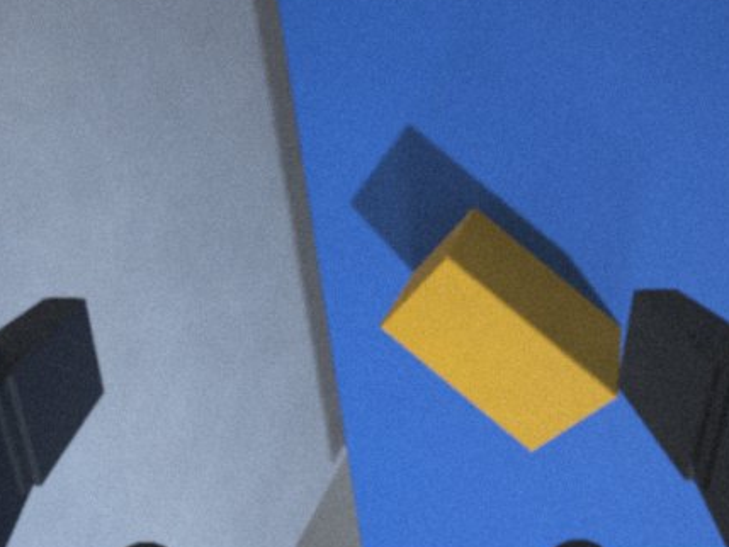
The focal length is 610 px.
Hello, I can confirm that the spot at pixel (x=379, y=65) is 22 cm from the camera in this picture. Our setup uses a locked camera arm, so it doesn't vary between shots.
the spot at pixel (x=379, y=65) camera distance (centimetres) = 22
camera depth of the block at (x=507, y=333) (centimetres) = 20
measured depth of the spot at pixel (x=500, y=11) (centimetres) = 20
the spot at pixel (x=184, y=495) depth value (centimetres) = 49
